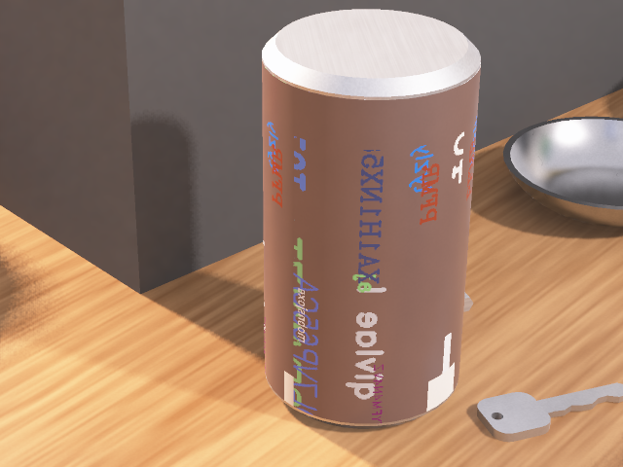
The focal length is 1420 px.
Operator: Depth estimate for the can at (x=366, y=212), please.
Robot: Somewhere near 0.418 m.
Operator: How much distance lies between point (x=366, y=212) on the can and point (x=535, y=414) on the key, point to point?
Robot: Estimated: 0.097 m.
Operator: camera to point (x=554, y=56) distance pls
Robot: It's about 0.662 m away.
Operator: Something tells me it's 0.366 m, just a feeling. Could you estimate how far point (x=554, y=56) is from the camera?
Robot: It's roughly 0.662 m from the lens.
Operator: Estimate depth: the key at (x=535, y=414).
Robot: The key at (x=535, y=414) sits about 0.462 m away.
